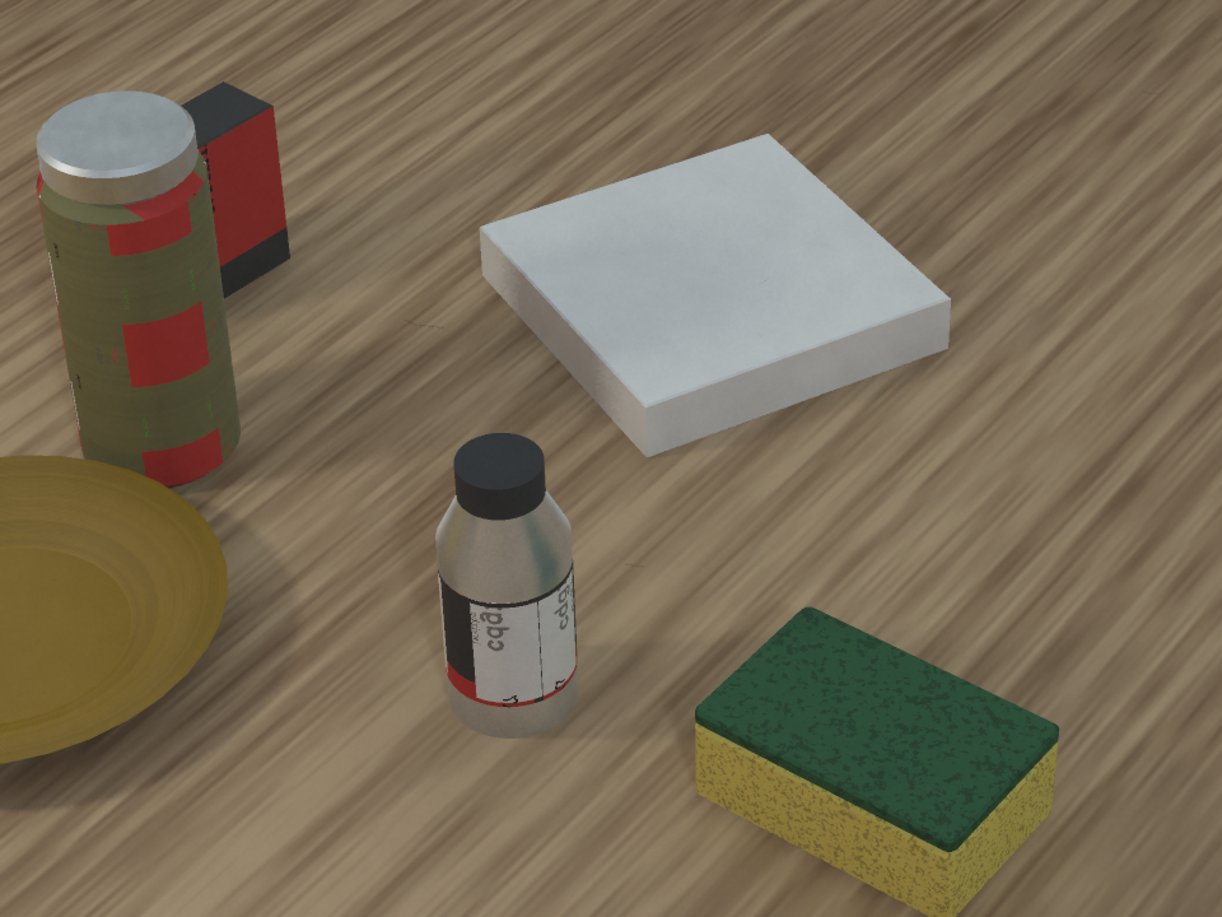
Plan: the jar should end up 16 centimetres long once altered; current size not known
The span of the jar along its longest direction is 15 centimetres.
